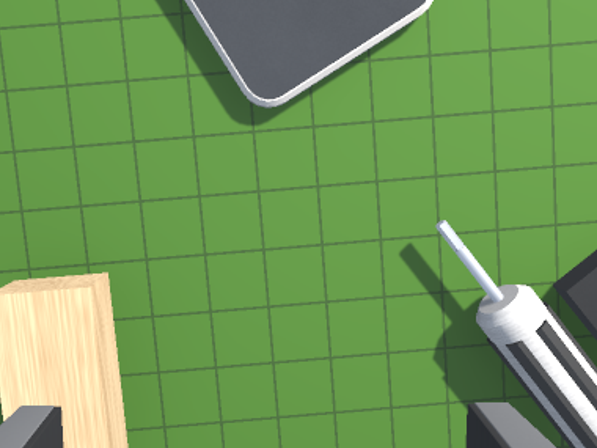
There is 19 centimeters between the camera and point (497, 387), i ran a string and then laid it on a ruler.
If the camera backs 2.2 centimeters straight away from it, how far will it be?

21.2 centimeters

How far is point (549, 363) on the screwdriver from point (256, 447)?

9.7 centimeters

